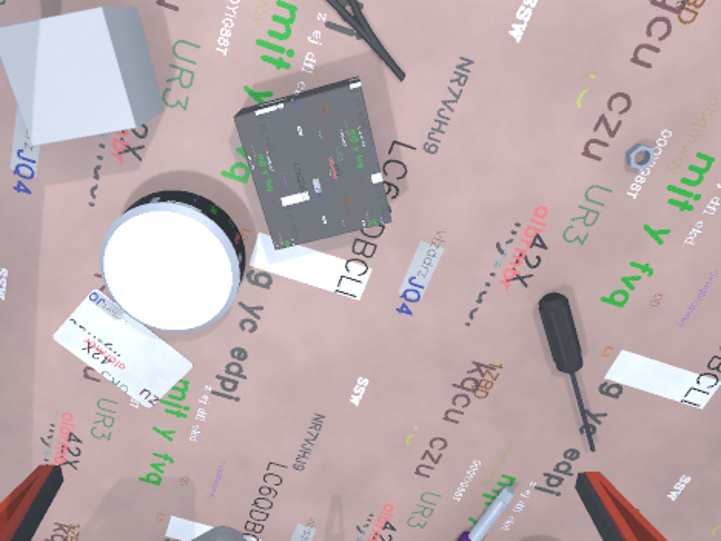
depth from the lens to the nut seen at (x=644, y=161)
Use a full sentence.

The range from the camera to the nut seen at (x=644, y=161) is 372 mm.

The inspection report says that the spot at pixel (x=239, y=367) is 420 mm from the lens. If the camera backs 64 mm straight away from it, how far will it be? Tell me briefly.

Going by the figure you gave, it's 484 mm.

